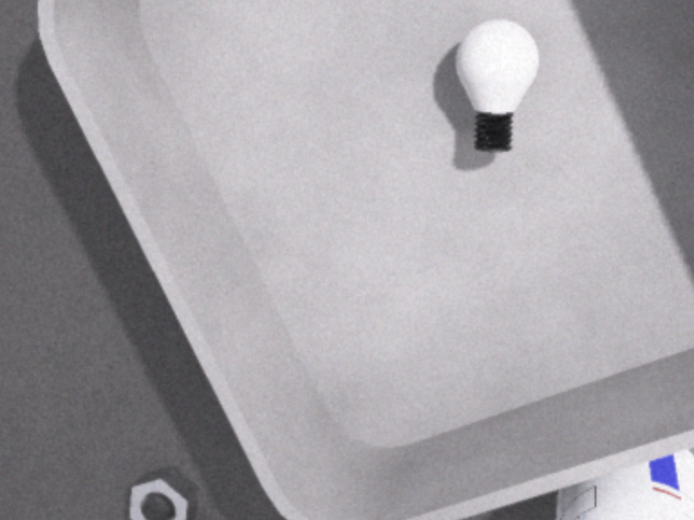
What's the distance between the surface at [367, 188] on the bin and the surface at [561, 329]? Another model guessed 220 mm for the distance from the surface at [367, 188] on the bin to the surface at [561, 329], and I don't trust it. about 91 mm
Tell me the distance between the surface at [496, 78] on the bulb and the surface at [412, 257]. about 83 mm
